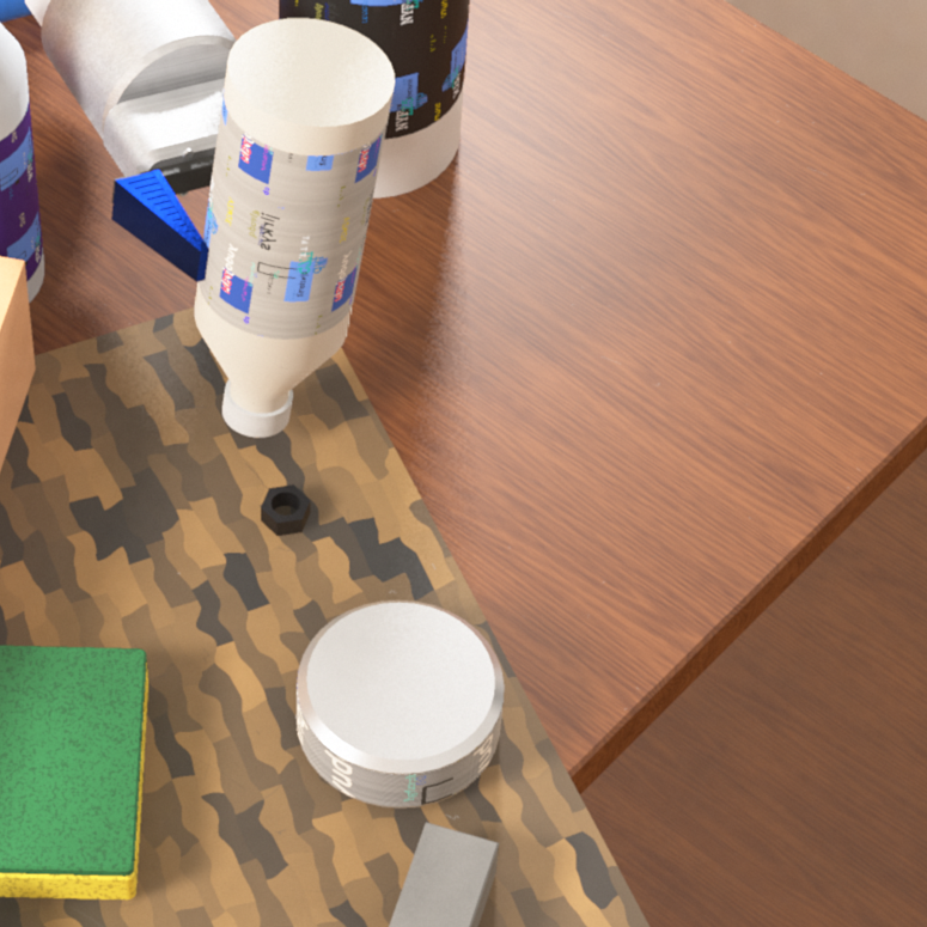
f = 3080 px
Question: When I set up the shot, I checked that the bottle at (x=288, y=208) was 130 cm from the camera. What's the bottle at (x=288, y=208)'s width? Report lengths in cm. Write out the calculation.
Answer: Distance from the camera ~ 130.0 cm (given)
Opposite edges: (208, 214), (364, 242)
Apparent size = sqrt((364 - 208)**2 + (242 - 214)**2) = 158 px
Physical size = distance from the camera * apparent size / focal length = 130.0 * 158 / 3080 = 6.7 cm
